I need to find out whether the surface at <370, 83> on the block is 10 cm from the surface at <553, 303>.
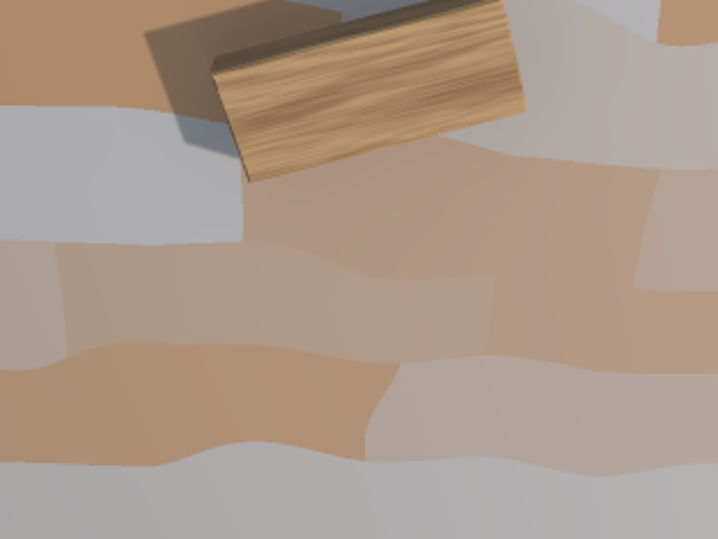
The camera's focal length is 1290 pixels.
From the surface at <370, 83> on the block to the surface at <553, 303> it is 8.2 cm.
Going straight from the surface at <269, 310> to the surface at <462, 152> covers 6.6 cm.
